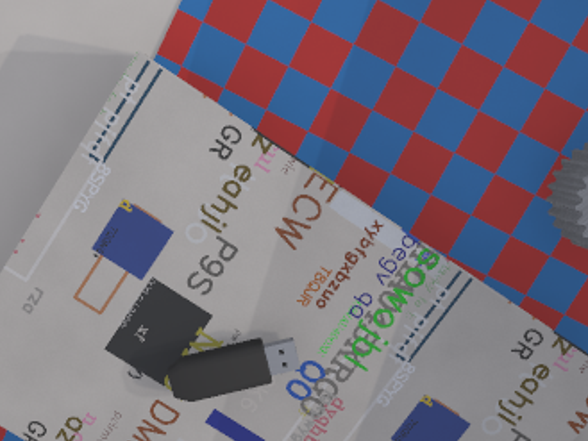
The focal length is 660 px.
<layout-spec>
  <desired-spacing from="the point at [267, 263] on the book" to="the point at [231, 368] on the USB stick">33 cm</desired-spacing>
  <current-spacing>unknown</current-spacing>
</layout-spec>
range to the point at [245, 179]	25.2 cm
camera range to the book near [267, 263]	25.8 cm
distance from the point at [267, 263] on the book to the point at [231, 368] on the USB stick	4.3 cm
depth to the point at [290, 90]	27.4 cm
